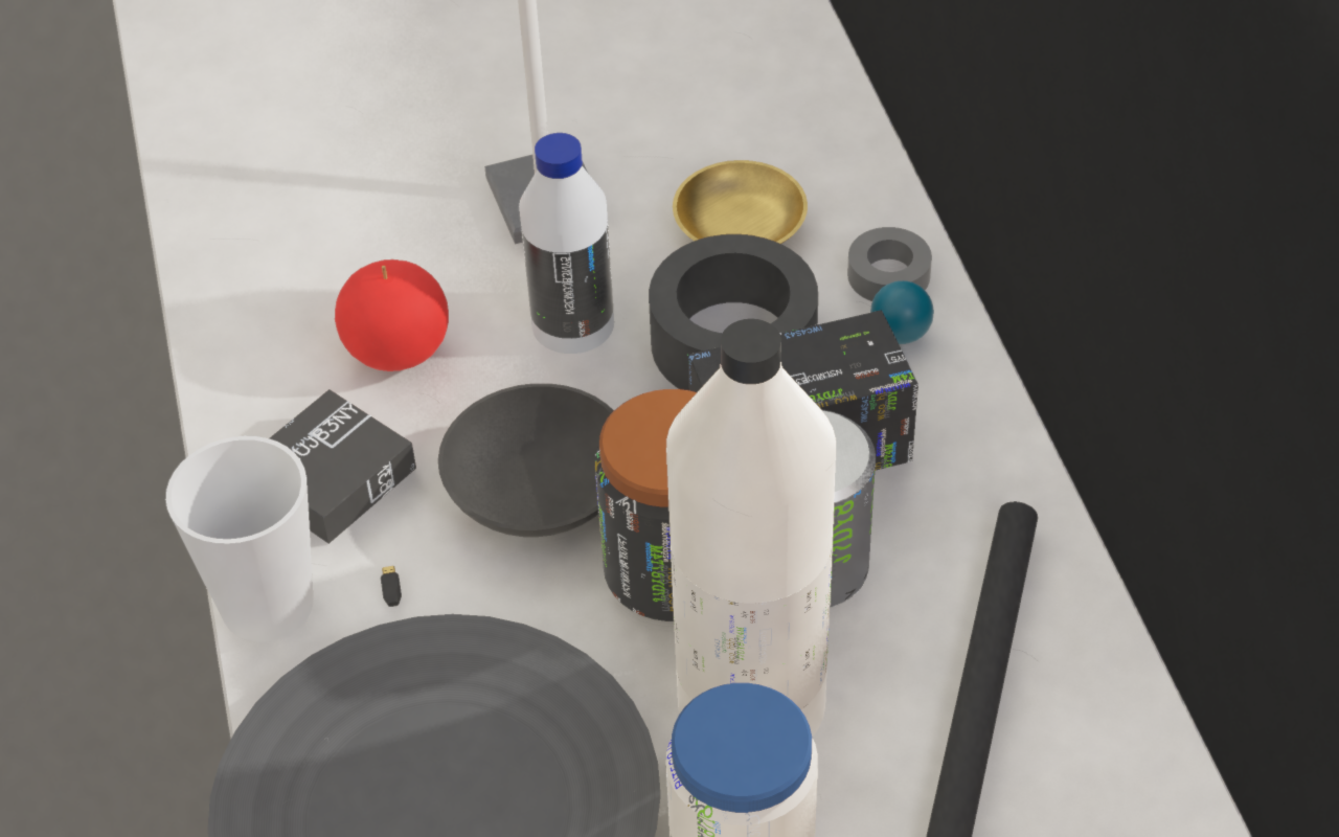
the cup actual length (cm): 12.6
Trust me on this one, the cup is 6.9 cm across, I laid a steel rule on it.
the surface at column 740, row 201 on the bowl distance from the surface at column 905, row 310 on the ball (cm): 17.2
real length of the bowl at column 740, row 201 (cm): 8.8
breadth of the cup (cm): 6.9
